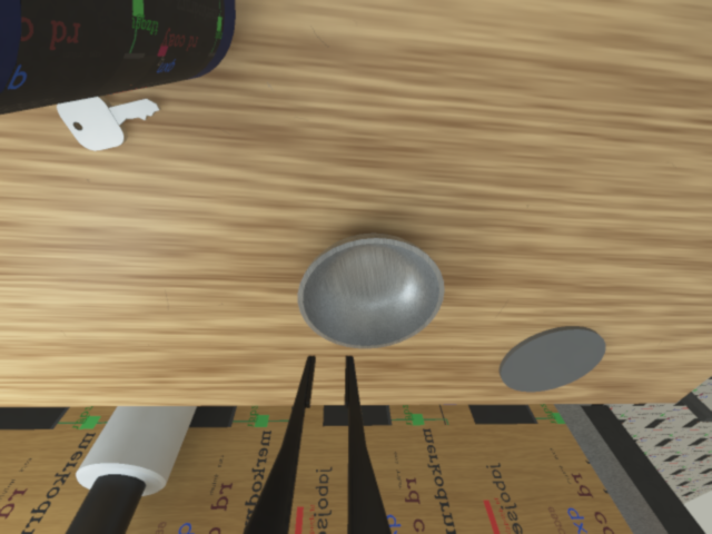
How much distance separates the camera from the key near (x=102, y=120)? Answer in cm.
13.8 centimeters
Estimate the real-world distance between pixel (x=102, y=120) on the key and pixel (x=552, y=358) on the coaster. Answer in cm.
35.3 centimeters
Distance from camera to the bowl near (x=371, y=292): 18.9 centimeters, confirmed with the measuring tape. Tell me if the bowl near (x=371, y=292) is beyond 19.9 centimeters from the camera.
no
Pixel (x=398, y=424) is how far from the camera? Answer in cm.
43.1 centimeters
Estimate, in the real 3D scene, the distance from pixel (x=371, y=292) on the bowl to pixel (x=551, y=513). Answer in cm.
40.1 centimeters
